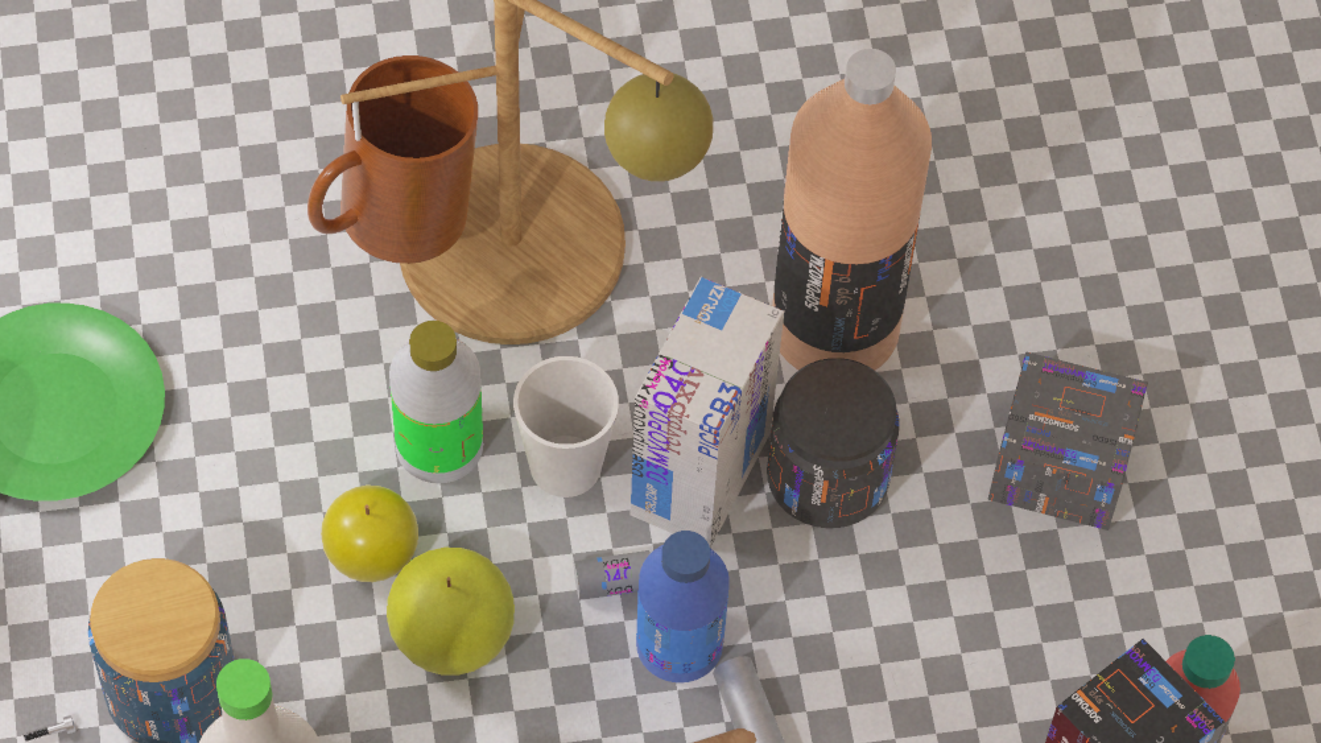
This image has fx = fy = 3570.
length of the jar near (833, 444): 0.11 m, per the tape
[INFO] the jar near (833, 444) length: 0.11 m
